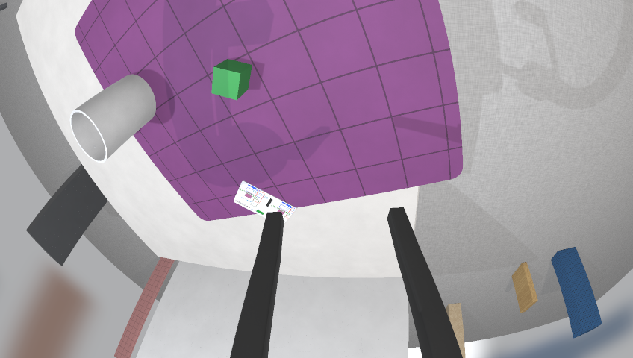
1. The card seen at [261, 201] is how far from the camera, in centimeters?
The camera is 35.6 cm from the card seen at [261, 201].
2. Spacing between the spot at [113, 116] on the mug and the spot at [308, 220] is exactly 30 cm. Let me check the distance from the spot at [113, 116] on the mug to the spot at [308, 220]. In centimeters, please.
30 cm
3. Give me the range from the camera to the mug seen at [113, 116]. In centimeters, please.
It's 20.4 cm away.
